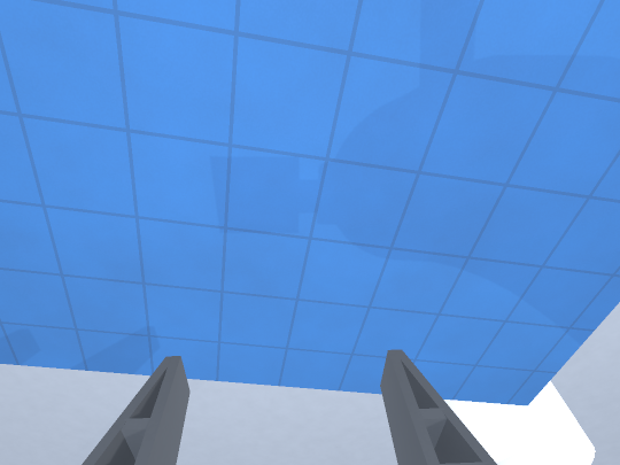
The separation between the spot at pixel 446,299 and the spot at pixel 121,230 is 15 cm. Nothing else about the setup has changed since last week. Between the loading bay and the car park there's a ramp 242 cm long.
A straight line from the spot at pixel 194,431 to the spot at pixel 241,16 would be 150 cm long.
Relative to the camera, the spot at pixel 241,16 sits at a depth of 11 cm.
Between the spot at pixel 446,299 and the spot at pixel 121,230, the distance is 15 cm.
